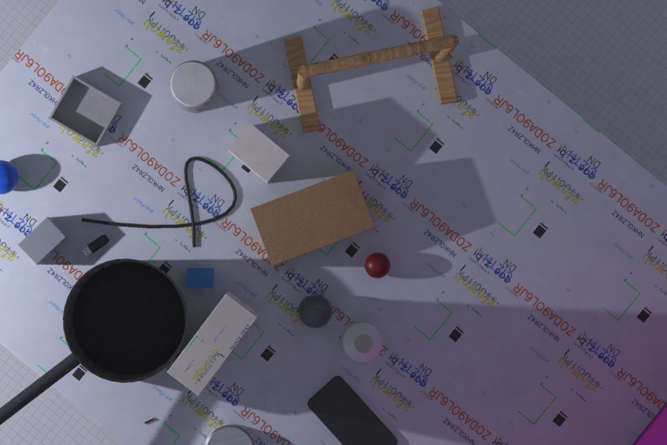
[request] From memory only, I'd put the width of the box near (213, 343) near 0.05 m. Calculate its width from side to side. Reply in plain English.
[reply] Somewhere near 0.06 m.
